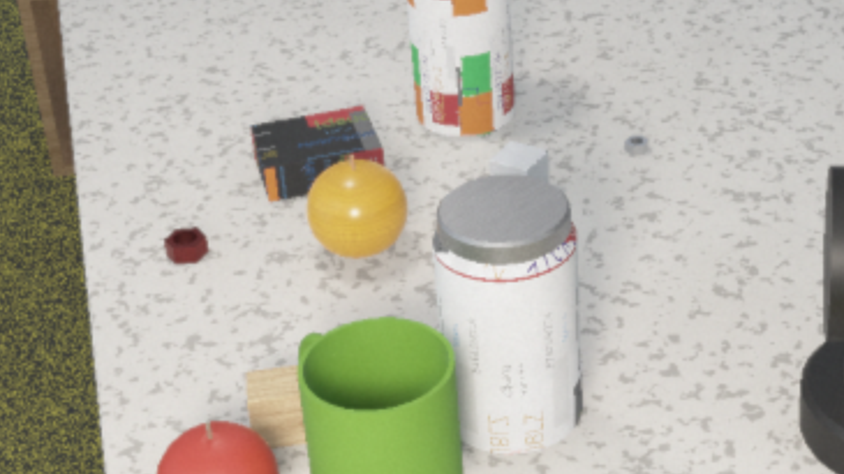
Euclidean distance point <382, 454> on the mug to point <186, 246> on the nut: 333 millimetres
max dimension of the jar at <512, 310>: 161 millimetres
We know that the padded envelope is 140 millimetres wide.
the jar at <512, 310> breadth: 78 millimetres
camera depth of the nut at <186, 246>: 1155 millimetres
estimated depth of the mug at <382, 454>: 880 millimetres
